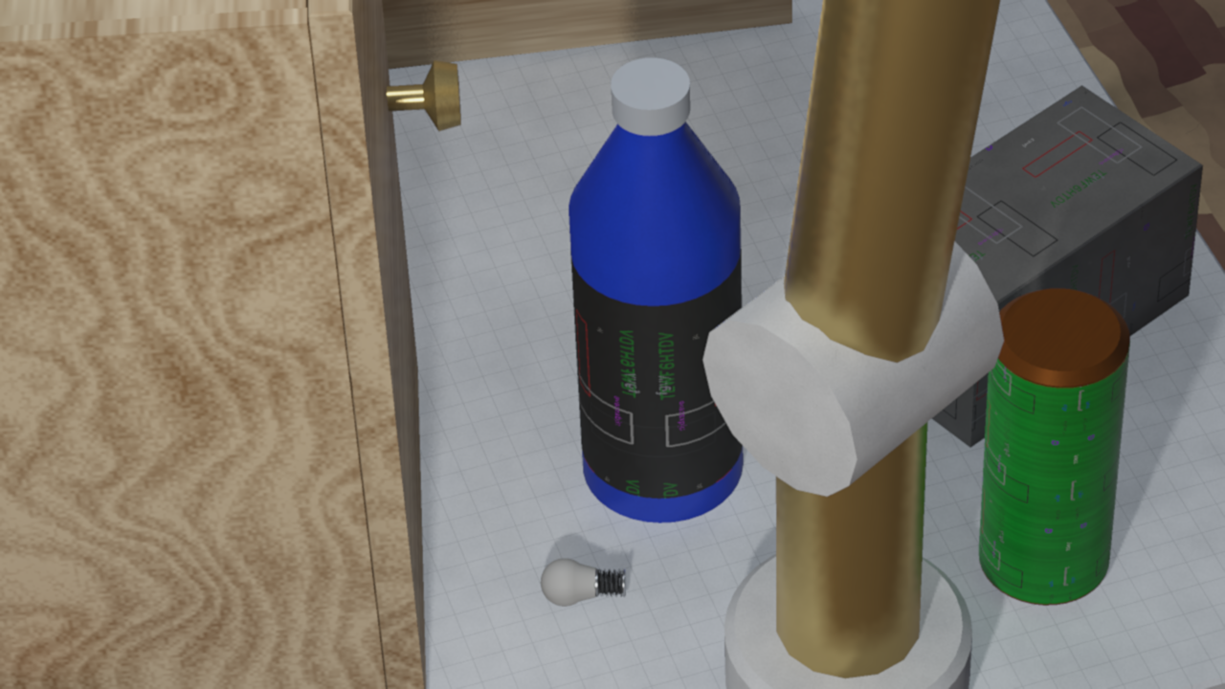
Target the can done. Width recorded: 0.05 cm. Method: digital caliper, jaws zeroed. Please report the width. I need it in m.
0.05 cm can't be right. It looks like about 0.05 m.

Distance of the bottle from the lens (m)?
Around 1.44 m

